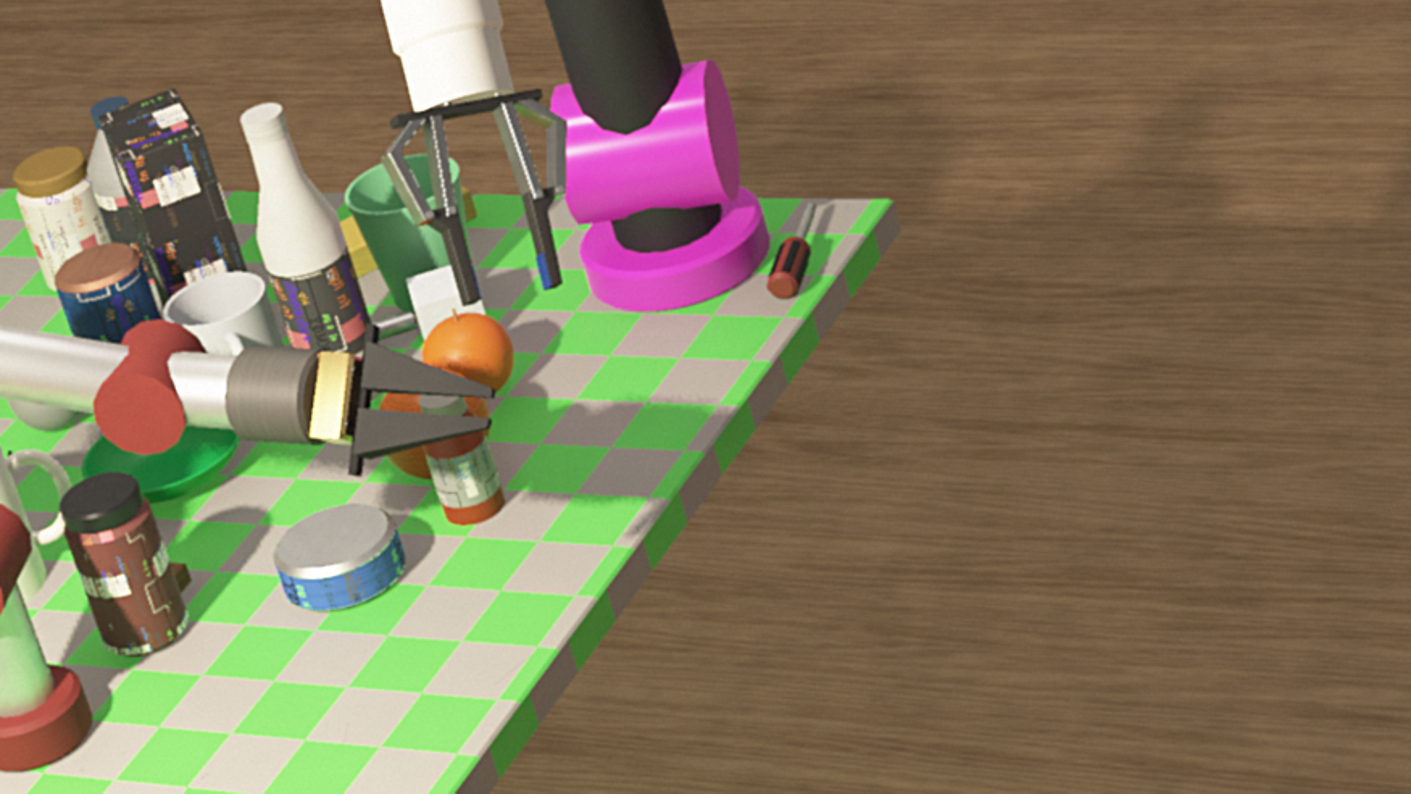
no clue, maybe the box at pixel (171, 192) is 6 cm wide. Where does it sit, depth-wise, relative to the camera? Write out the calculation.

Physical size ~ 6.7 cm
Opposite edges: (131, 211), (217, 182)
Apparent size = sqrt((217 - 131)**2 + (211 - 182)**2) = 91 px
Focal length ~ 4430 px
Depth = focal length * physical size / apparent size = 4430 * 6.7 / 91 = 326.2 cm
